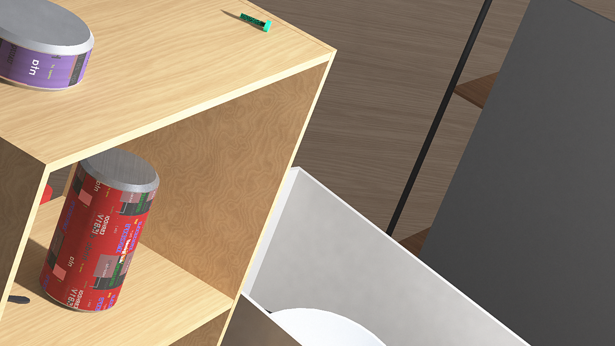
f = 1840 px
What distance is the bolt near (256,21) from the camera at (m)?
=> 1.47 m
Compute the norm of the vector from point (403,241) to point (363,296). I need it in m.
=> 1.25 m
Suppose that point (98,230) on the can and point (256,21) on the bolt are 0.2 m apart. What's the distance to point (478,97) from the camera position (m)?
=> 2.86 m
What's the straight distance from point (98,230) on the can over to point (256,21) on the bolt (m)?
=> 0.2 m
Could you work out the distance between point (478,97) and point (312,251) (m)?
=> 1.04 m
